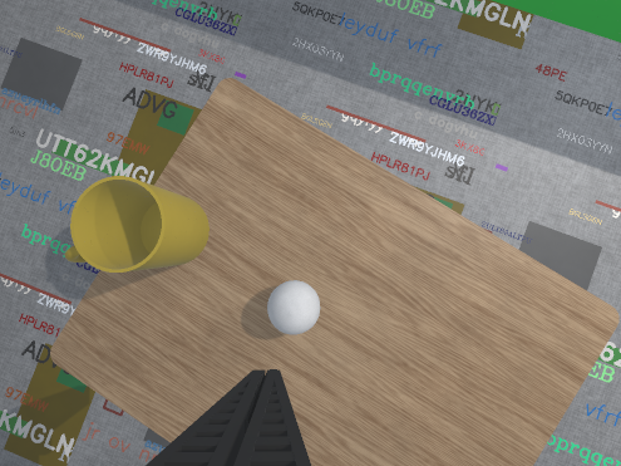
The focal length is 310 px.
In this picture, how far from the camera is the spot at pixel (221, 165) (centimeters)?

37.7

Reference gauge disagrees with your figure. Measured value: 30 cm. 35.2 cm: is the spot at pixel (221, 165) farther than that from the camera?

No.

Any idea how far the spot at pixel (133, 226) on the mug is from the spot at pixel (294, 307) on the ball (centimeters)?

16.6

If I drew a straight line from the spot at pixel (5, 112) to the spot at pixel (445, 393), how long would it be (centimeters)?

49.9

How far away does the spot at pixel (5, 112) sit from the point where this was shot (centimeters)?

31.3

